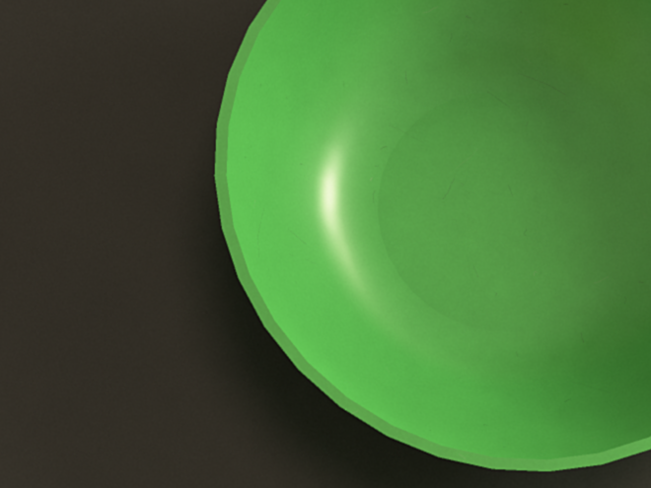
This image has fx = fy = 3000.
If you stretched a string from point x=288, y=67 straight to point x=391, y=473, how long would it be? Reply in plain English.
Measured point to point, point x=288, y=67 and point x=391, y=473 are 111 millimeters apart.
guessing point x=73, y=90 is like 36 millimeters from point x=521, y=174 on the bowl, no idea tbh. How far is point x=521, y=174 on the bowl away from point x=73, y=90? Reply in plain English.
The direct distance between point x=521, y=174 on the bowl and point x=73, y=90 works out to 123 millimeters.
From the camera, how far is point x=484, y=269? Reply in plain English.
Point x=484, y=269 is at a depth of 804 millimeters.
